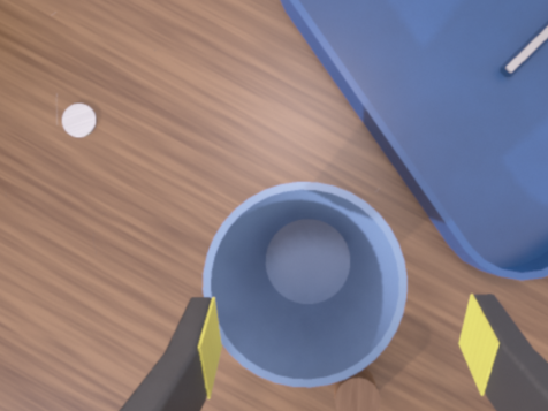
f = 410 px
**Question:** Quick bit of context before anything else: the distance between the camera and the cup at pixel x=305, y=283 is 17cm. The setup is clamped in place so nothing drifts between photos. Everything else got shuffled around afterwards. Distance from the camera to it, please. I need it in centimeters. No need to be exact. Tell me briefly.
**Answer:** 17cm.

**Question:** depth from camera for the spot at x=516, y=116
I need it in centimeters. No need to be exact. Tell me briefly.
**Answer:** The depth is 16cm.

